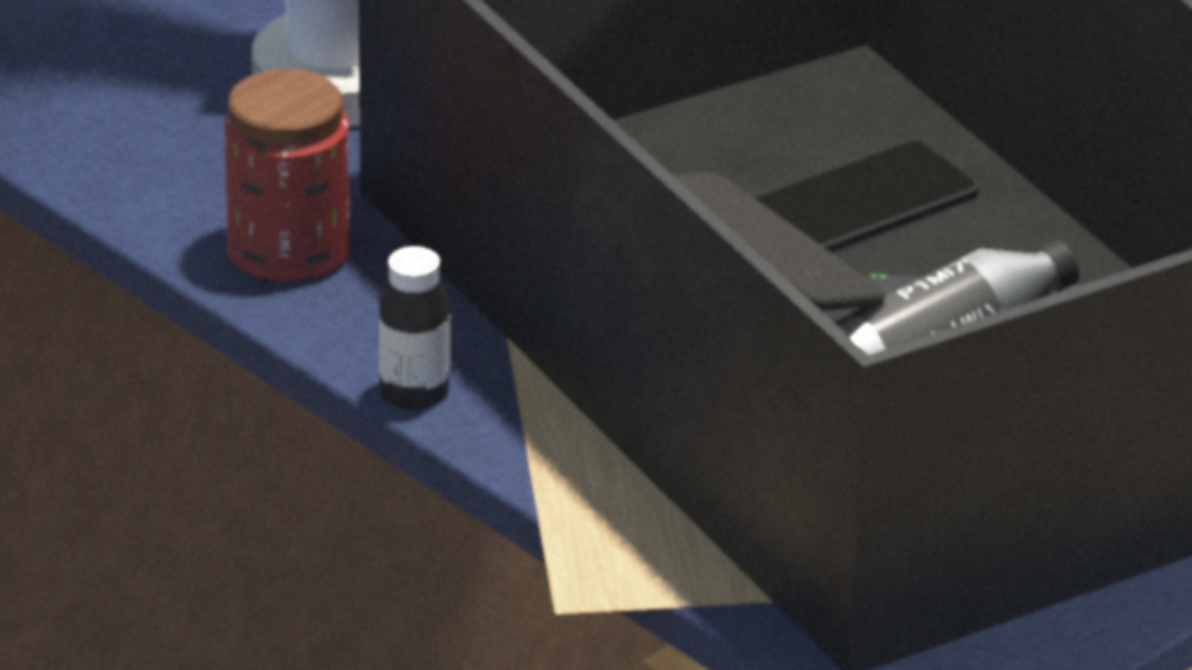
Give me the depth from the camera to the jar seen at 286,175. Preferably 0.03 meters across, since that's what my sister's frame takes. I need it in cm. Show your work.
Real size ~ 7.8 cm
Edge pixels: (226, 176), (348, 176)
Apparent size = 348 - 226 = 122 px
Focal length ~ 5620 px
Depth = focal length * real size / apparent size = 5620 * 7.8 / 122 = 359.3 cm
